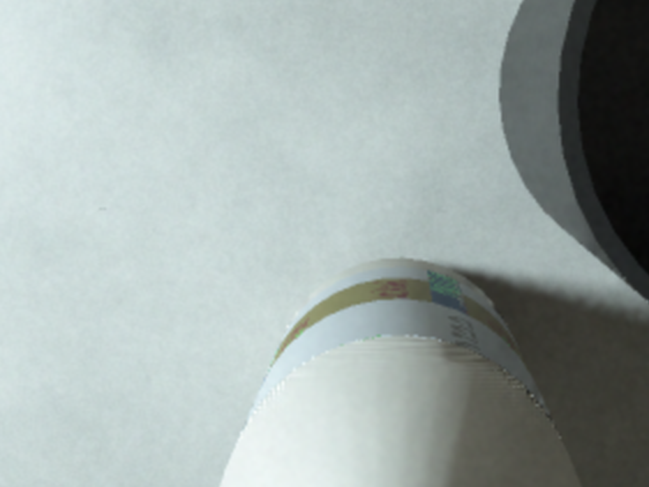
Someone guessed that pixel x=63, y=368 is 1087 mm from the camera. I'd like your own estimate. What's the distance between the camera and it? 292 mm from the camera.
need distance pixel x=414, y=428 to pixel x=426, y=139 124 mm or so.
